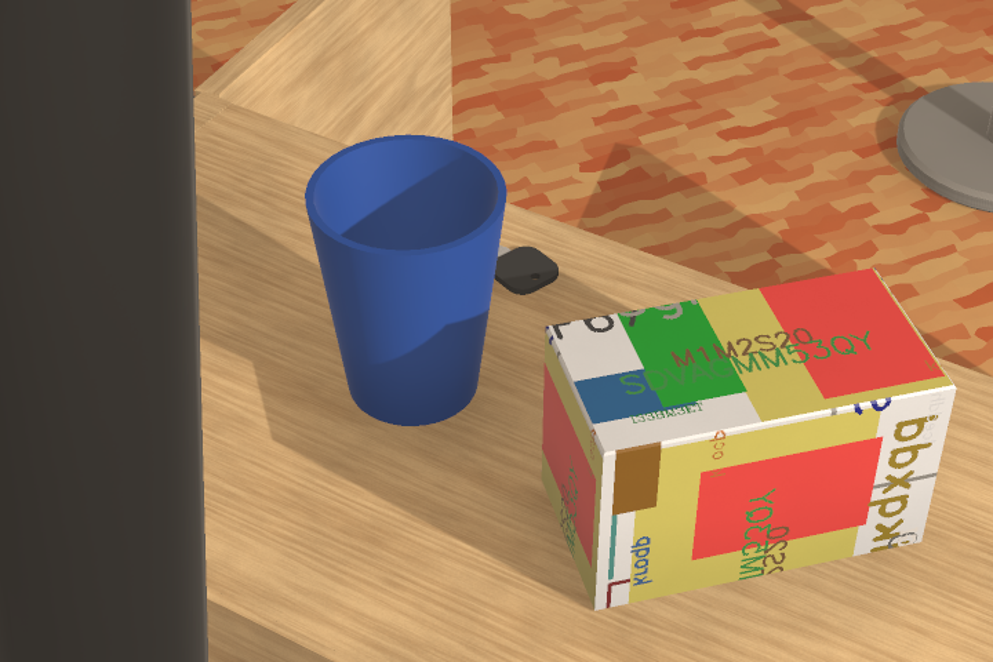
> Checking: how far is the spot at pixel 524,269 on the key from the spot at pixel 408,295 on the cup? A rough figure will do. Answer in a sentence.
The 3D distance between the spot at pixel 524,269 on the key and the spot at pixel 408,295 on the cup comes to 13 centimetres.
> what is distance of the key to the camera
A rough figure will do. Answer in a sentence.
In camera coordinates, the key has a depth of 74 centimetres.
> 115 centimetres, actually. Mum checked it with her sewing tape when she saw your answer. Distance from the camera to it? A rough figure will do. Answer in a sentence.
The range from the camera to the key is 115 centimetres.
